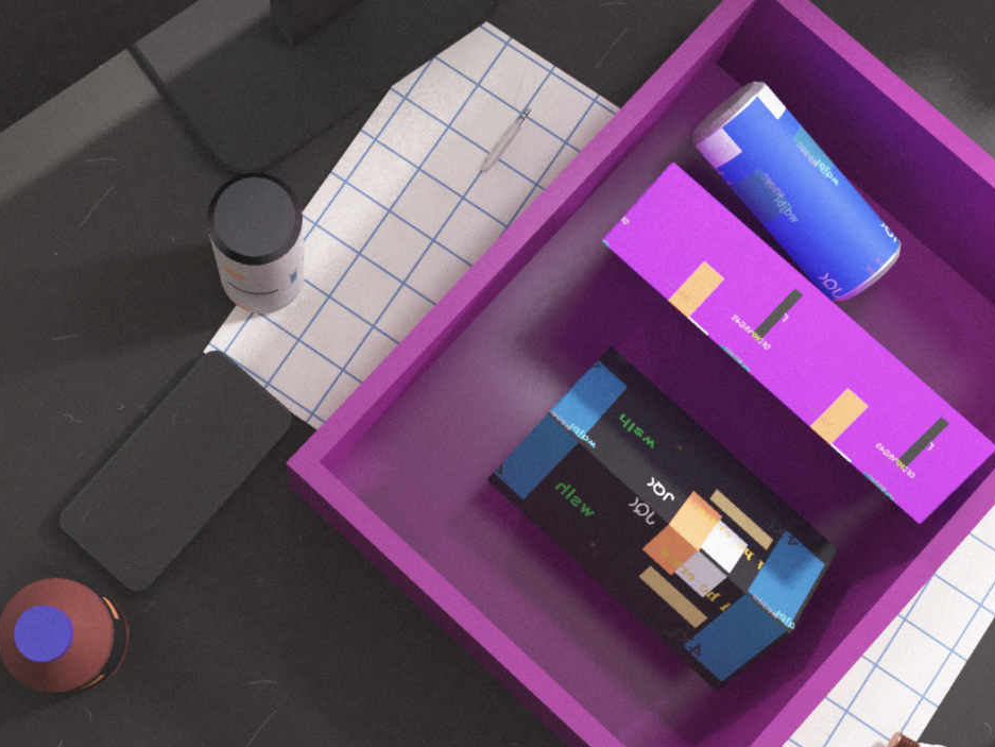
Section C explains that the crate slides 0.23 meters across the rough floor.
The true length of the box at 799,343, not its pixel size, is 0.23 meters.
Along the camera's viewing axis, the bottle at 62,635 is 0.89 meters out.
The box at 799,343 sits 0.88 meters from the camera.
